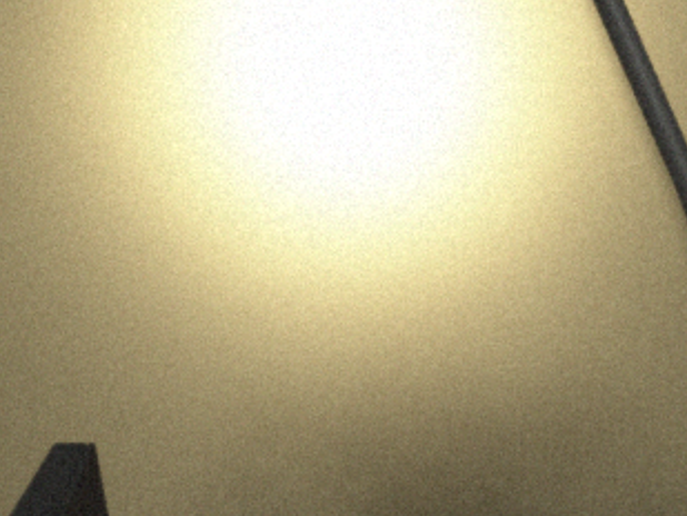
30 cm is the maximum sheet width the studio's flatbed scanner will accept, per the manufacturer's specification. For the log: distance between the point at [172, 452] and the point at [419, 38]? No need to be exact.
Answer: ~10 cm
